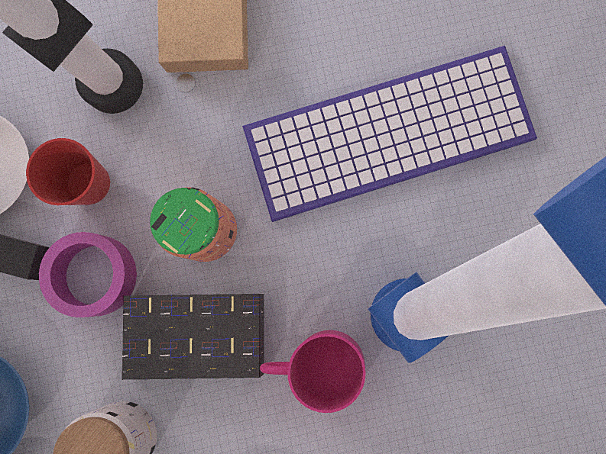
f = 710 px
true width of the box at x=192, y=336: 10 cm.
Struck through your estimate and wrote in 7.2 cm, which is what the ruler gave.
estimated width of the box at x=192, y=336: 7.2 cm.
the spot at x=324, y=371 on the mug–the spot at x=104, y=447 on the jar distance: 19.3 cm.
